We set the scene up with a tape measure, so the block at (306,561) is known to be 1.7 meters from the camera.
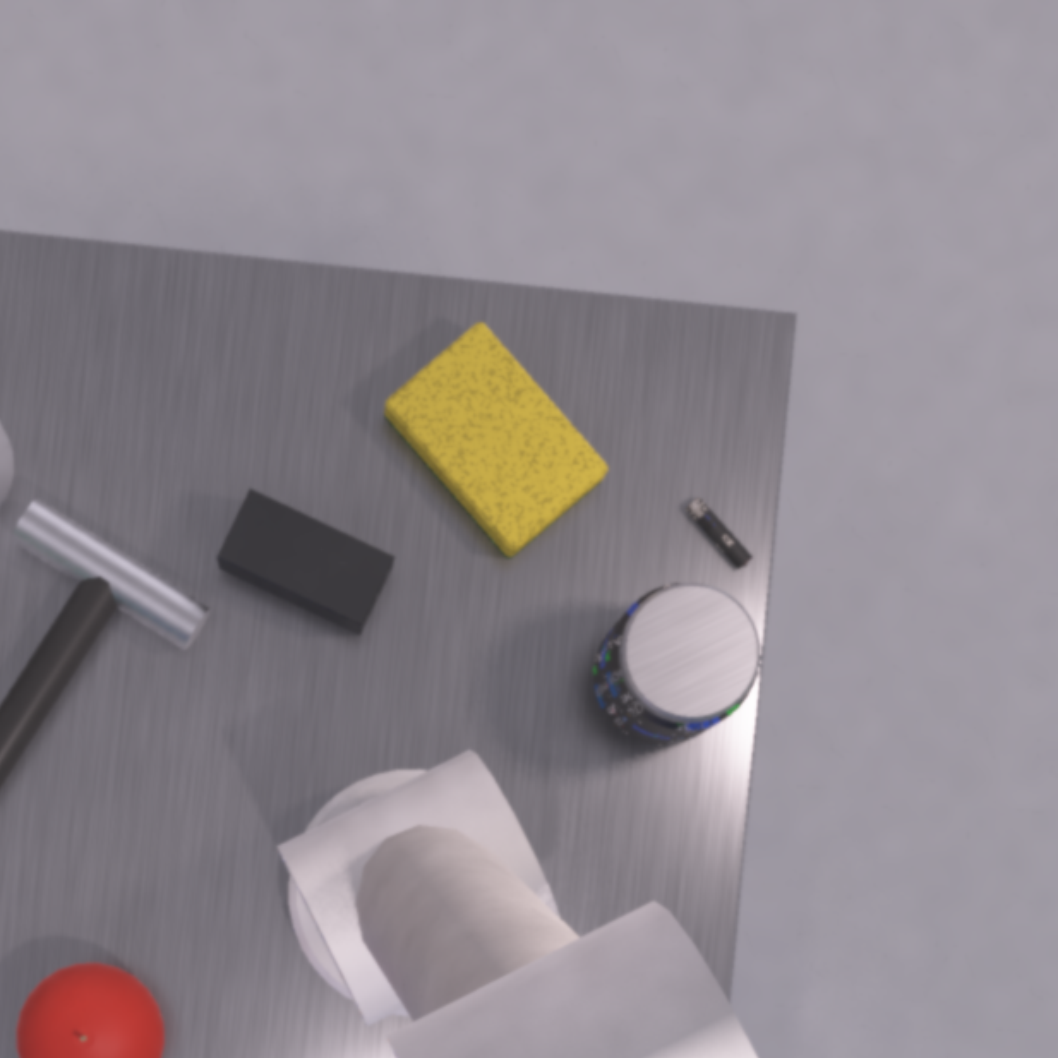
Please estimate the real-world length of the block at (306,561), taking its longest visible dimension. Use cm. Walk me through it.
Depth = 170.0 cm (given)
Opposite edges: (232, 527), (378, 596)
Apparent size = √((378 − 232)² + (596 − 527)²) = 161 px
Focal length ≈ 2420 px
Physical size = depth × apparent size / focal length = 170.0 × 161 / 2420 = 11.3 cm
